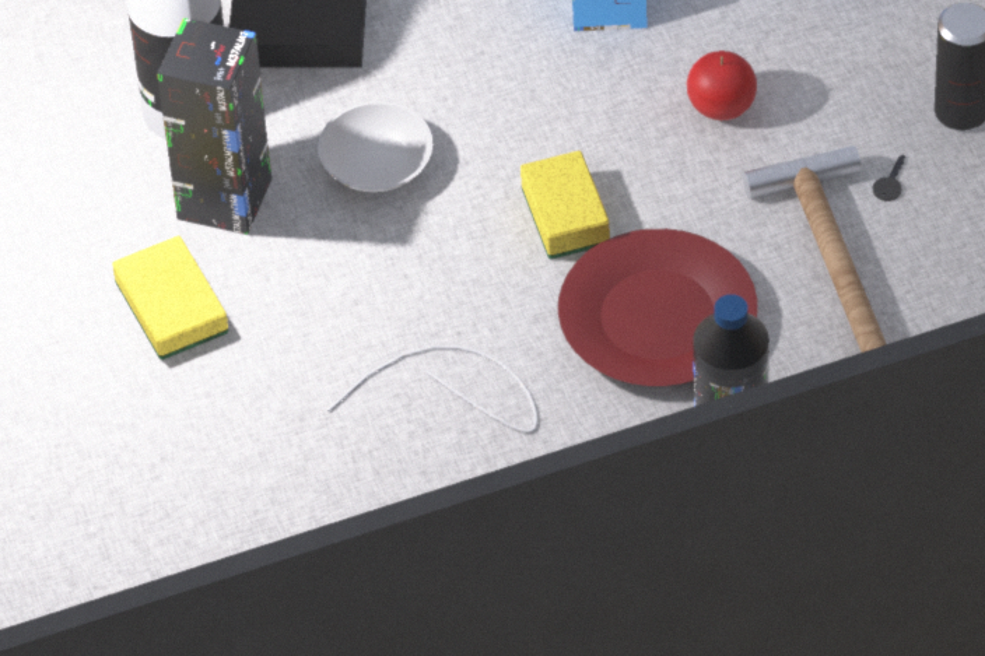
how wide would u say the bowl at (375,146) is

0.11 m.

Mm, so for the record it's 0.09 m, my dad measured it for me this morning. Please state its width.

0.09 m.

